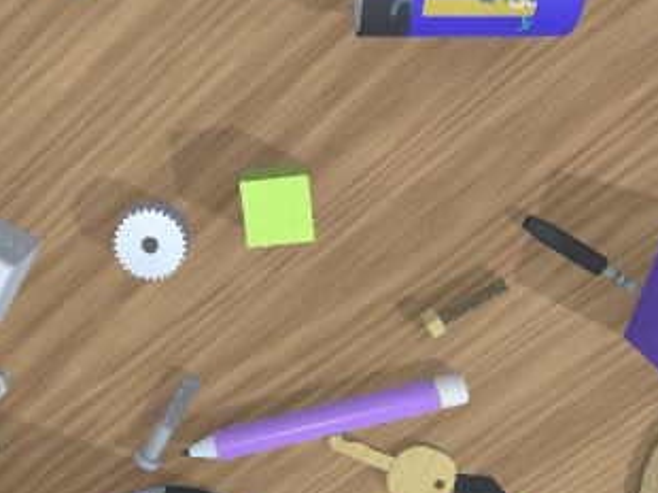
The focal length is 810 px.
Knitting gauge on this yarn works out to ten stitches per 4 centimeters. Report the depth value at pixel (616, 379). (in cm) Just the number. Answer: 29.6
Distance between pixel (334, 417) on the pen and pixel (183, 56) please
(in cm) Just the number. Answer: 13.3
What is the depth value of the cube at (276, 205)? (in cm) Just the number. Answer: 25
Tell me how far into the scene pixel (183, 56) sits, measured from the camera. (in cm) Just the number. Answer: 25.7
